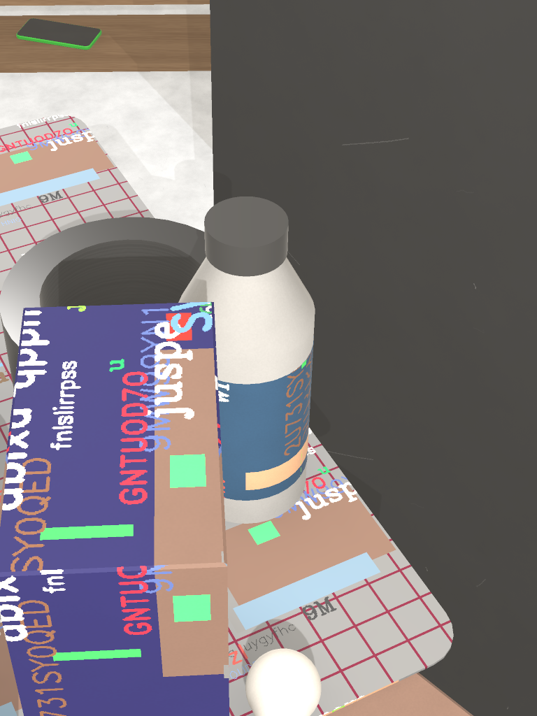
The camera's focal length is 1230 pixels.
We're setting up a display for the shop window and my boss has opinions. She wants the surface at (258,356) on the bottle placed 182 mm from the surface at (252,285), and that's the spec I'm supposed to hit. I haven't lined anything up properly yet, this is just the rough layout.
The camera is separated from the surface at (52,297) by 565 mm.
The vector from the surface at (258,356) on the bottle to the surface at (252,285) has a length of 27 mm.
